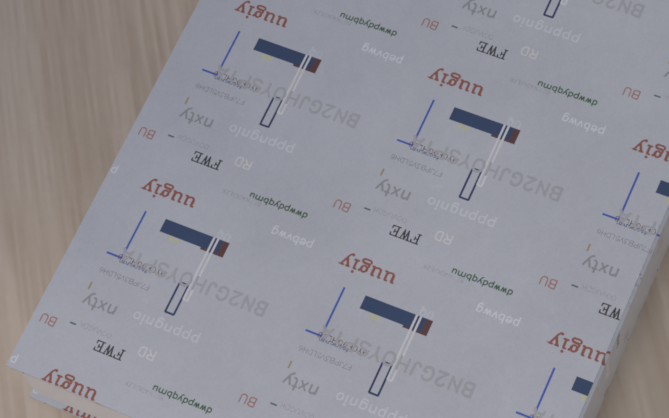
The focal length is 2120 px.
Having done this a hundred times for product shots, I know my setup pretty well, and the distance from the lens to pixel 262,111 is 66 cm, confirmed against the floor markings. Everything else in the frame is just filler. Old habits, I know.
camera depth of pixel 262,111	66 cm
